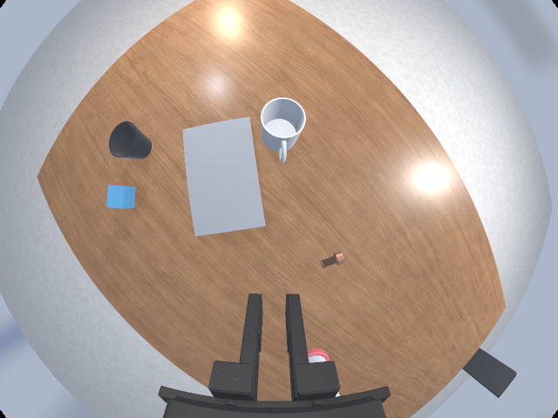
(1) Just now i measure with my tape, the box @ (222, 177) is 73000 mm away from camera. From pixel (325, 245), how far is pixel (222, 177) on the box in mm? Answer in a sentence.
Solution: I get 285 mm.
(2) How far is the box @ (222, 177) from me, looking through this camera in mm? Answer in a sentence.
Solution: About 456 mm, going by the photo. Is 73000 mm a typo?
